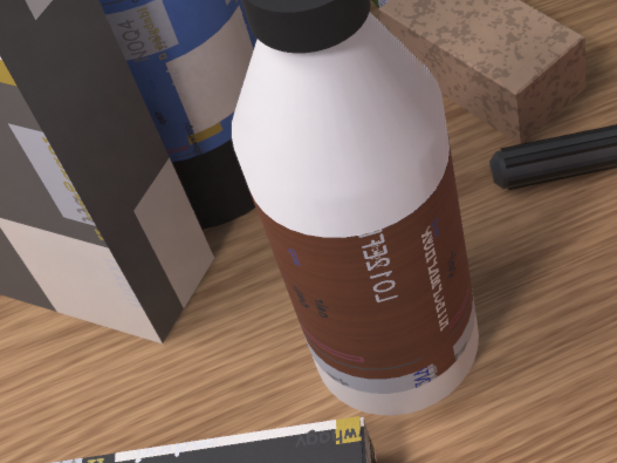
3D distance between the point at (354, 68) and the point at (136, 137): 11.4 centimetres
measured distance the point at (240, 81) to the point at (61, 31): 9.1 centimetres
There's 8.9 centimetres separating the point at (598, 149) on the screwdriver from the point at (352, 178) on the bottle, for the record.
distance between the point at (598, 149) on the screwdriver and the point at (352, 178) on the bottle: 8.9 centimetres
